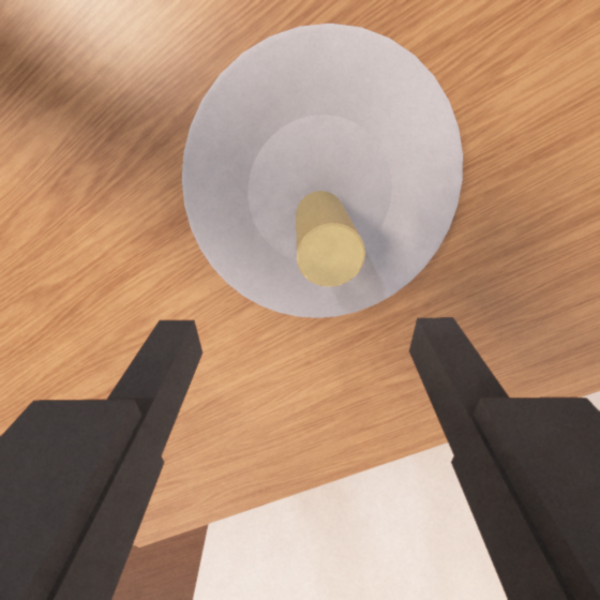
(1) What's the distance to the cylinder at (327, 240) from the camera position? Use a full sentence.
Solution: Seen from the camera, the cylinder at (327, 240) lies at a depth of 6 inches.
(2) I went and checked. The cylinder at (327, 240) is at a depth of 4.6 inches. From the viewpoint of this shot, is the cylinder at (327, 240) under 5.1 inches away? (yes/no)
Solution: Yes.
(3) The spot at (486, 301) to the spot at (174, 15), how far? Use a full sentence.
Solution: In the real scene, the spot at (486, 301) and the spot at (174, 15) are separated by 9.2 inches, point to point.
